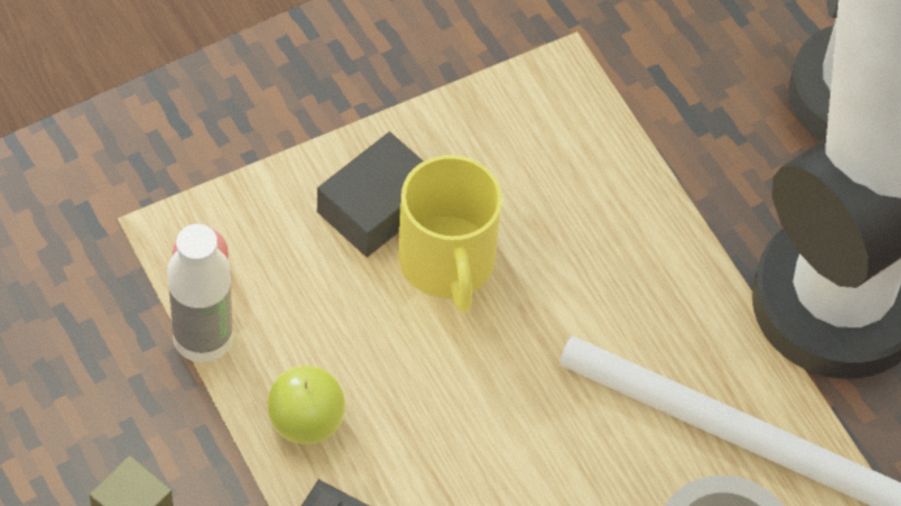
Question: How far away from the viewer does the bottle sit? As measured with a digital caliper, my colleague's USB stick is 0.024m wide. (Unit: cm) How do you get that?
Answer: True span ≈ 4.6 cm
Opposite edges: (169, 295), (229, 291)
Span in pixels = √((229 − 169)² + (295 − 291)²) = 60 px
Focal length ≈ 2610 px
Depth = focal length × true span / span in pixels = 2610 × 4.6 / 60 = 200.1 cm
